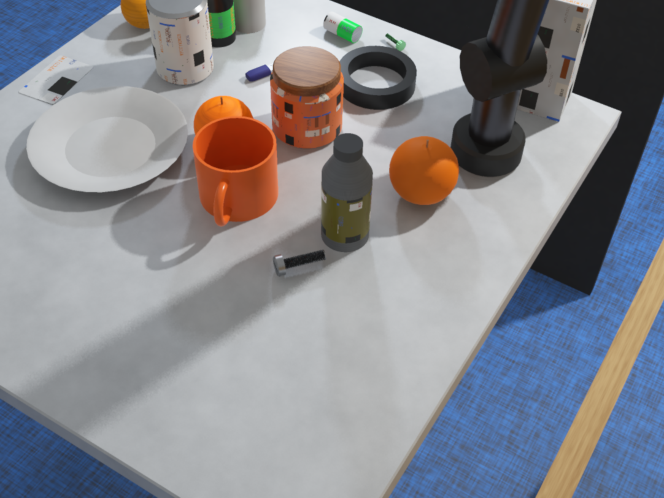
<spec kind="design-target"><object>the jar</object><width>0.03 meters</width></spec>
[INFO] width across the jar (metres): 0.084
